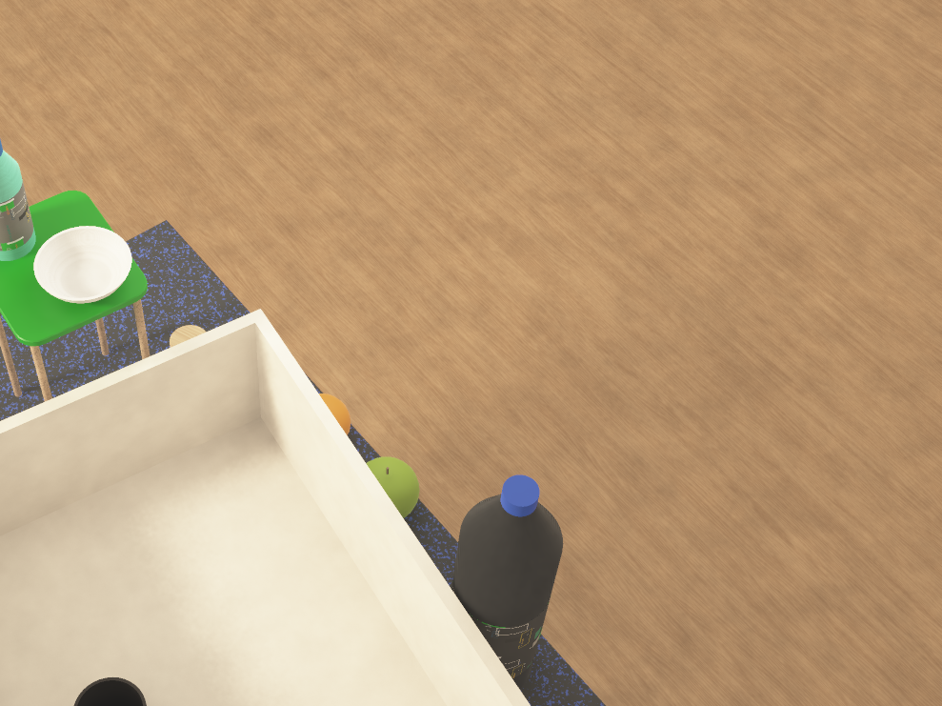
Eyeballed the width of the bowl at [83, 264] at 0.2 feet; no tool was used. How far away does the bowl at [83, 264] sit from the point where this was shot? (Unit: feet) 4.6 feet
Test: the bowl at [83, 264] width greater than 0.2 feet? yes
